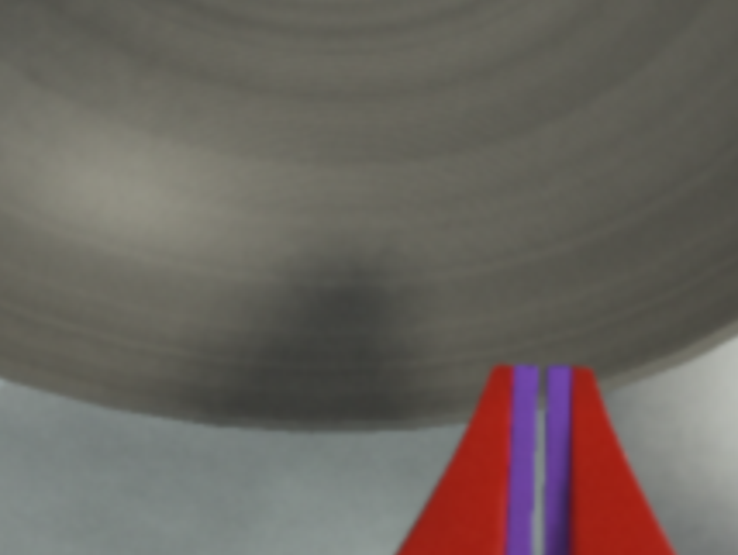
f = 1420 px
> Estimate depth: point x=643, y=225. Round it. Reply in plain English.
Maybe 21 centimeters.
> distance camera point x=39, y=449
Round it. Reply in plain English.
33 centimeters, roughly.
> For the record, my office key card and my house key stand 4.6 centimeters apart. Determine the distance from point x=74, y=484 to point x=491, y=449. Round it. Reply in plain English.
Straight line: 22 centimeters.
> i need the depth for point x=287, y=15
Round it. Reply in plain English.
The depth is 22 centimeters.
